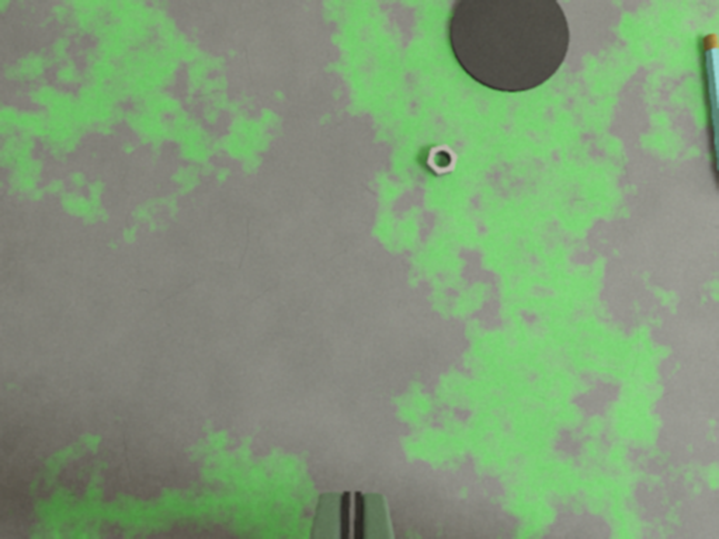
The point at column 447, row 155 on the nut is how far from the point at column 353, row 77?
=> The point at column 447, row 155 on the nut and the point at column 353, row 77 are 3.5 inches apart.
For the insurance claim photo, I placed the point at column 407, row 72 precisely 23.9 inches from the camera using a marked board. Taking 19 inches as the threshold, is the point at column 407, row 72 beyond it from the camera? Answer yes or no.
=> Yes
